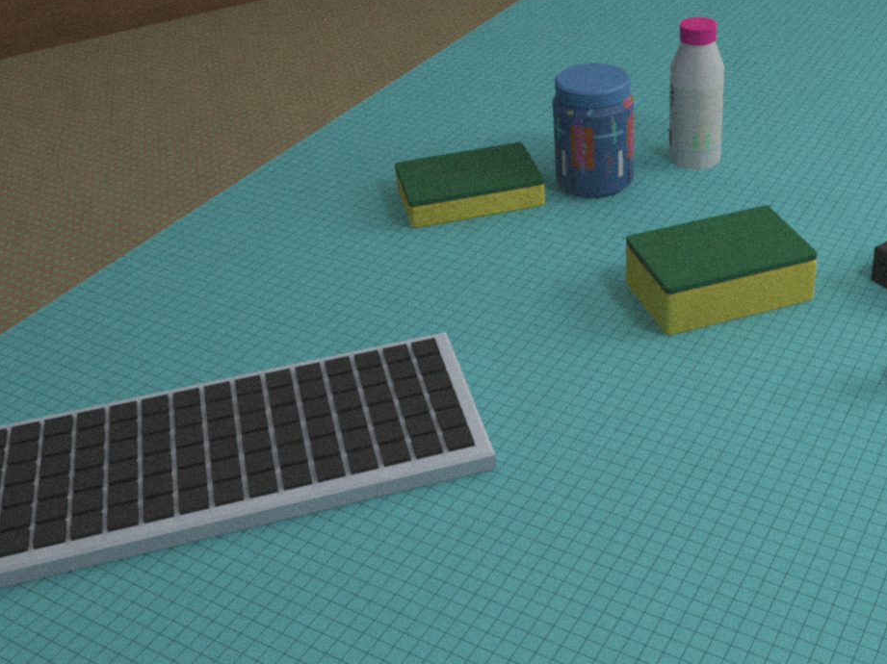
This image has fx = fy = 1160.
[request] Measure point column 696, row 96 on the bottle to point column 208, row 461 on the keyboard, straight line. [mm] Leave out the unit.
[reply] 489
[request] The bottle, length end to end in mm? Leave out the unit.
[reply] 127
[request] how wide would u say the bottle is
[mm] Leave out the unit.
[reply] 44
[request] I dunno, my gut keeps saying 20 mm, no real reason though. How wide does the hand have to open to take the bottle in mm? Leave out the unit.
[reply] 44
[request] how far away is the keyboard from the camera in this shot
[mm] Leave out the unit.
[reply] 679
